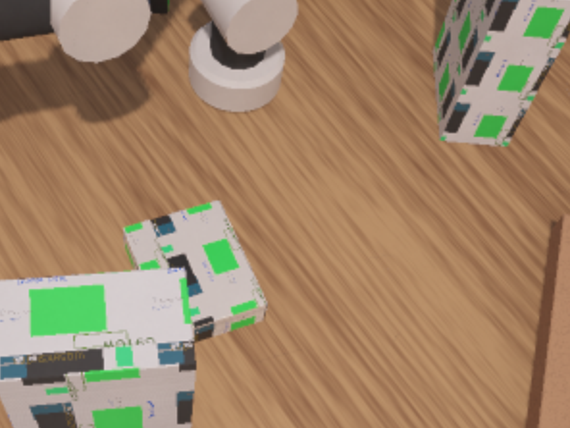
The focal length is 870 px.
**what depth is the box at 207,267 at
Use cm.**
61.6

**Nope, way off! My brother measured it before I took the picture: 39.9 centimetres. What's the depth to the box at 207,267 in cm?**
39.9

